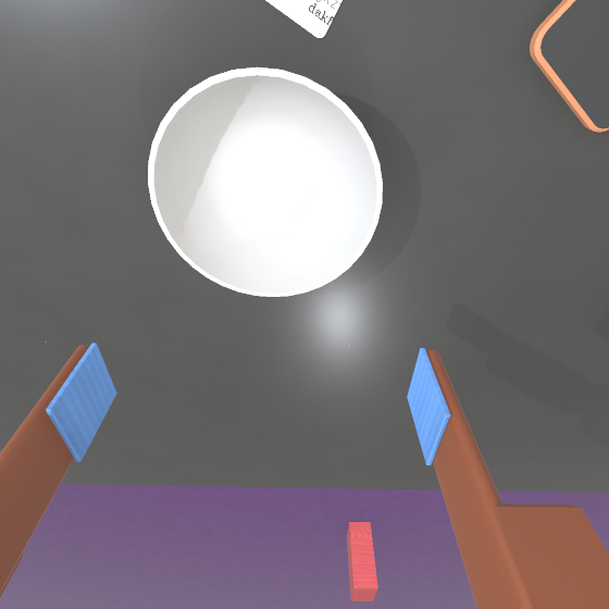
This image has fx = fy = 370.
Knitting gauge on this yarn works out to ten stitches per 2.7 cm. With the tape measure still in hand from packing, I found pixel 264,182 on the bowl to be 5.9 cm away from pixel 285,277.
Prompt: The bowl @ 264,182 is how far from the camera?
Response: 21.9 cm

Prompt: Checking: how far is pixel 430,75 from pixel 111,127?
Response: 17.3 cm

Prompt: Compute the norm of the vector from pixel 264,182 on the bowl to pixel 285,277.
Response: 5.9 cm

